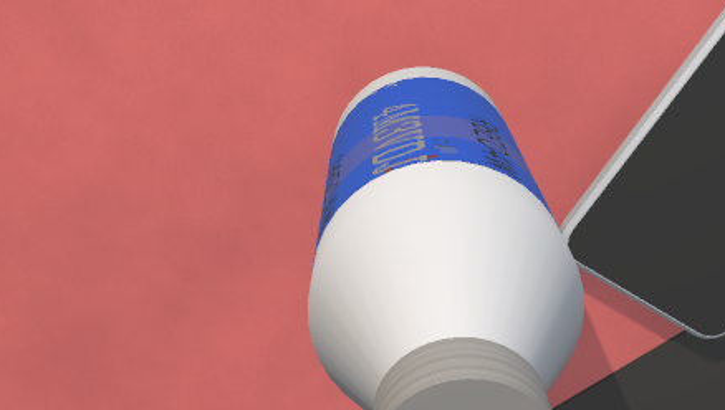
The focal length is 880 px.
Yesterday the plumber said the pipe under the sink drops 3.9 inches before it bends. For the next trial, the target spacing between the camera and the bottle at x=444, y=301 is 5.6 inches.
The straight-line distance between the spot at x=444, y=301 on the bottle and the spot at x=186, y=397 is 7.6 inches.
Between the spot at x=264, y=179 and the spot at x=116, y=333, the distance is 3.2 inches.
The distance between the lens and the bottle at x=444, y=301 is 6 inches.
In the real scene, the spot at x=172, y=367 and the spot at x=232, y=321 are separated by 1.2 inches, point to point.
